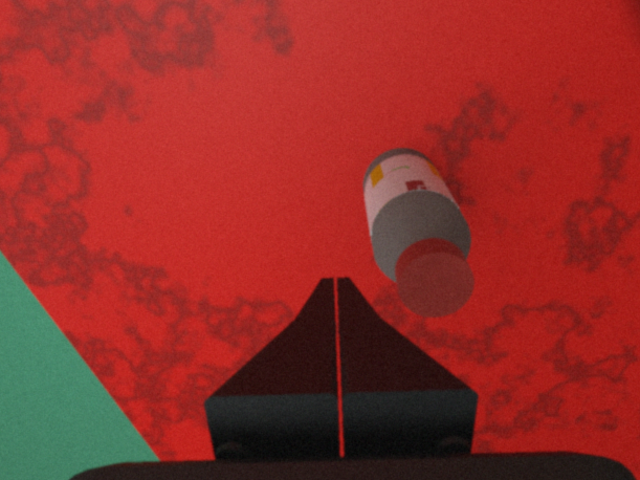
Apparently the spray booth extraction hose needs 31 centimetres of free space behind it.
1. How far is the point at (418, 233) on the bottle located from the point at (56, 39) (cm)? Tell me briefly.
Around 22 centimetres, point to point.
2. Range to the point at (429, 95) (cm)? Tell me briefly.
About 29 centimetres.
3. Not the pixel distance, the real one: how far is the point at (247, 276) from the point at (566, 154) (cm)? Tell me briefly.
Roughly 21 centimetres.
